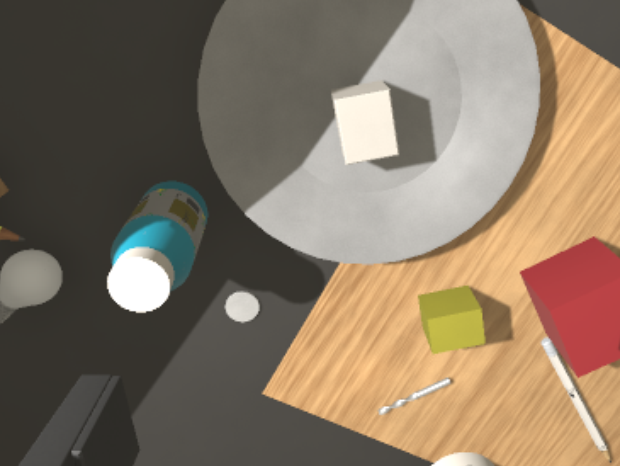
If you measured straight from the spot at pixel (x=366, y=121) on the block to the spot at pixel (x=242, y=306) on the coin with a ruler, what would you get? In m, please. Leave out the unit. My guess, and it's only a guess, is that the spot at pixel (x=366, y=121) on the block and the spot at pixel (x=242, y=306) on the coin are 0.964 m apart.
0.162
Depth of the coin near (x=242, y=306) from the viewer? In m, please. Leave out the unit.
0.444
